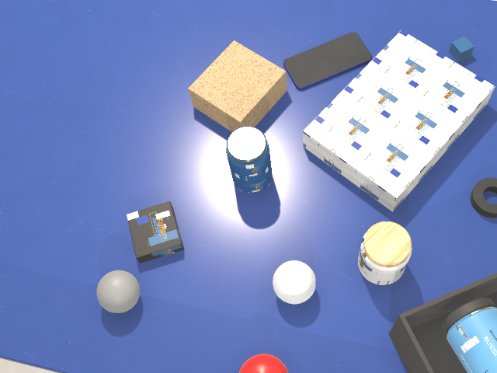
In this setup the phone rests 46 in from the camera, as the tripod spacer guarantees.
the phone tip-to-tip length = 6.1 in.
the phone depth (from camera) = 46 in.
